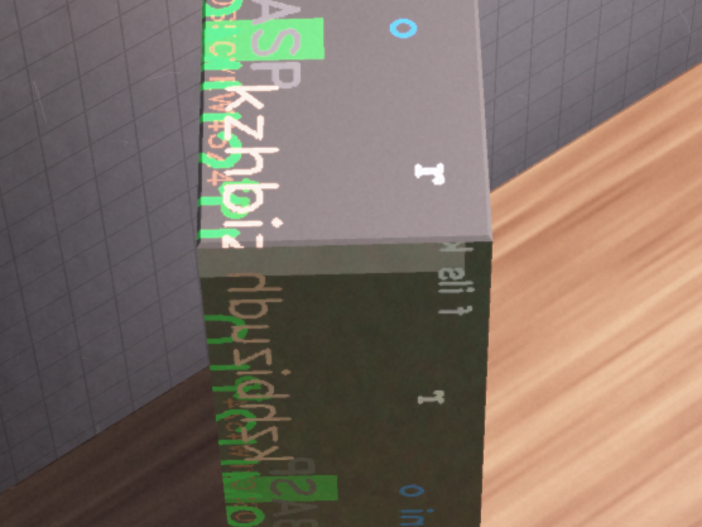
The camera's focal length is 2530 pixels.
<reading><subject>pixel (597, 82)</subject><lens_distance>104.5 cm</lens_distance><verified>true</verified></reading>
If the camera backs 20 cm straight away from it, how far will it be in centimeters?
Going by the figure you gave, it's 124.5 cm.
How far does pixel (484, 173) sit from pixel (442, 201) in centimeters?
1.1 cm
